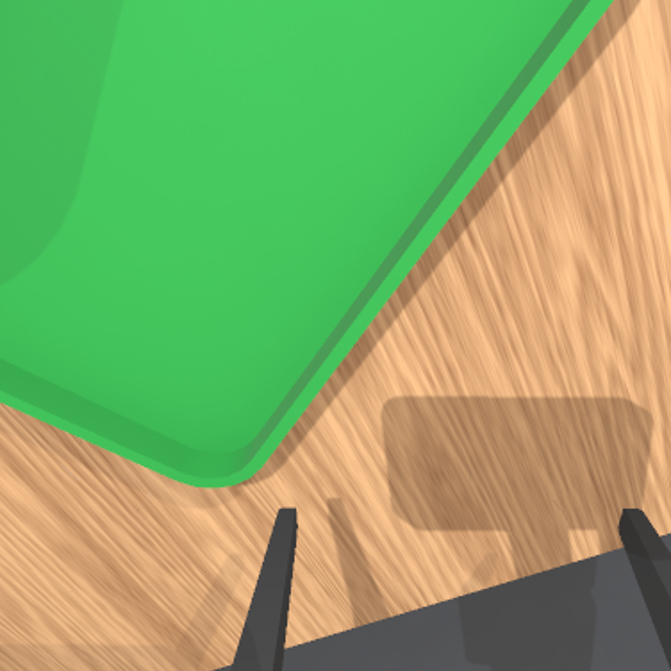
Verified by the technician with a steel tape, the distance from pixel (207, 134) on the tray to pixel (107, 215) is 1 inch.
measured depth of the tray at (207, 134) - 5 inches
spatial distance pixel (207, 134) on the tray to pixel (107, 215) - 1 inch
